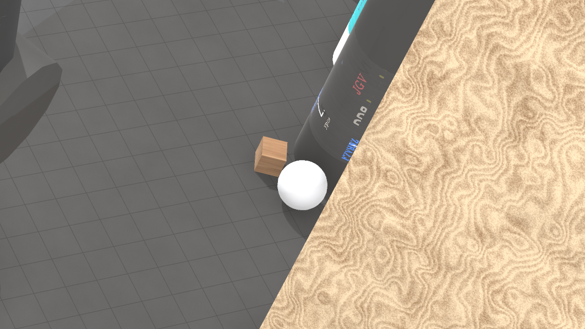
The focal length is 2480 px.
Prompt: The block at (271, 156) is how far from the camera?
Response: about 1.99 metres

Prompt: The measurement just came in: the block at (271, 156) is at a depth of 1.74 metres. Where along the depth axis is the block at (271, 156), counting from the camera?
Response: 1.74 metres

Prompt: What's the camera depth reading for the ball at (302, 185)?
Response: about 1.72 metres

